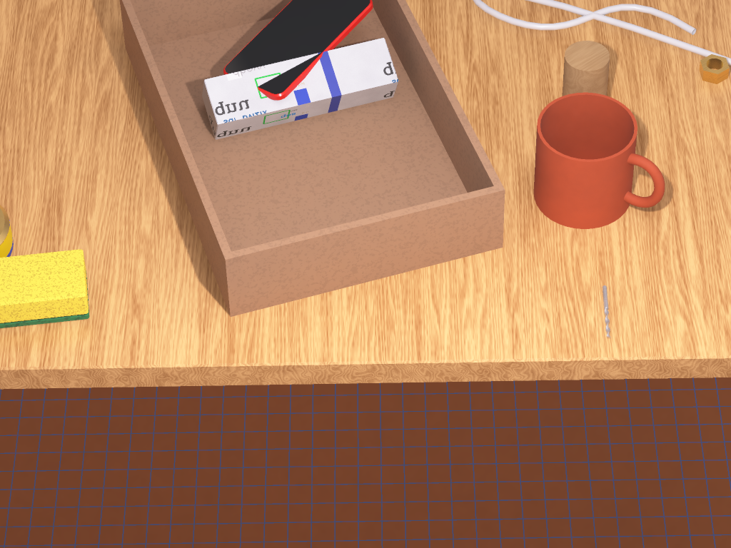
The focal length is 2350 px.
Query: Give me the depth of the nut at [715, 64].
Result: 2.31 m
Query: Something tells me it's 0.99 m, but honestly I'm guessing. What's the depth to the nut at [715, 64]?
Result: 2.31 m
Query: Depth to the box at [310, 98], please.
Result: 2.23 m
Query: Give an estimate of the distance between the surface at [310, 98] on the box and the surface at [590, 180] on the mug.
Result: 0.29 m
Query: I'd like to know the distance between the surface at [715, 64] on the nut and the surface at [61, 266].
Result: 0.68 m
